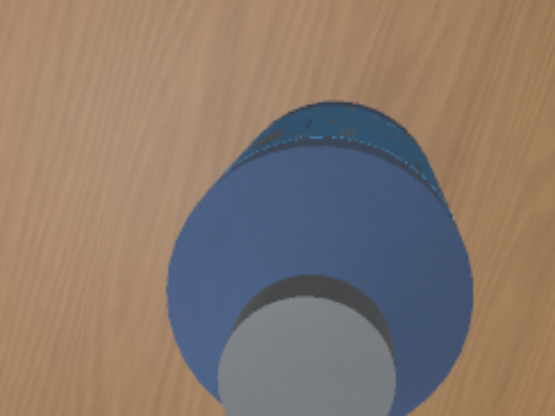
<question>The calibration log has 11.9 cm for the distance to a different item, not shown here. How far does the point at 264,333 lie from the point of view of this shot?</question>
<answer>14.9 cm.</answer>
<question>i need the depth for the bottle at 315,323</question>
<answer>14.8 cm.</answer>
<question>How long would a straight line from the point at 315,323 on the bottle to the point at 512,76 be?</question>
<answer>16.4 cm.</answer>
